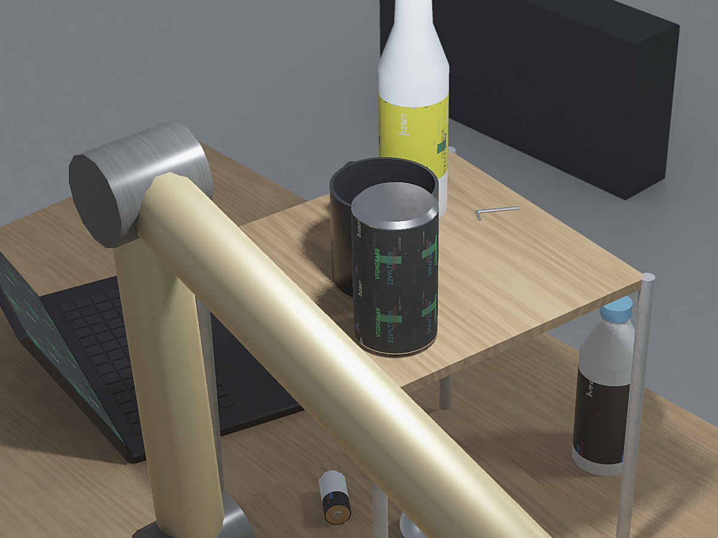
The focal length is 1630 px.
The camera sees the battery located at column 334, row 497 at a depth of 1552mm.
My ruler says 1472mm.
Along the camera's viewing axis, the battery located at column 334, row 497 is 1472mm out.
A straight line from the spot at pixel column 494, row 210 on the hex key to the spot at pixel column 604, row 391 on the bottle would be 229mm long.
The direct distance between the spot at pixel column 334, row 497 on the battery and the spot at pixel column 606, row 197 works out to 2260mm.
